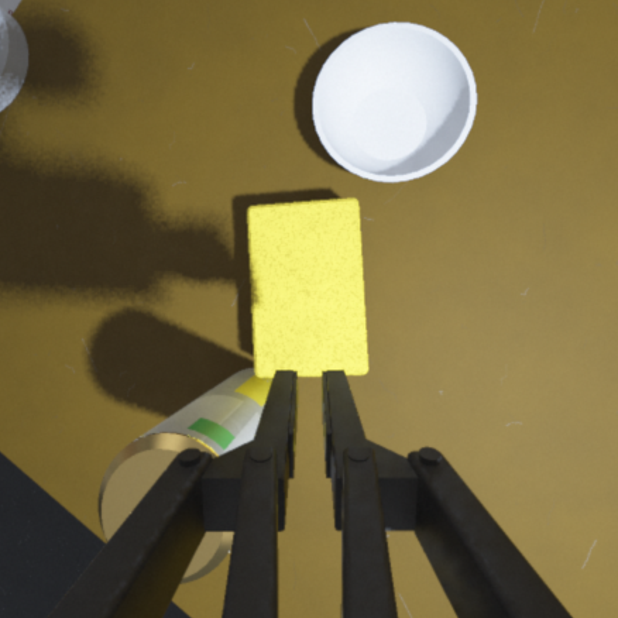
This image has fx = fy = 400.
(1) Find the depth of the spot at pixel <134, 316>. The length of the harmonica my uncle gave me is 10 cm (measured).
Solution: I'd estimate 29 cm.
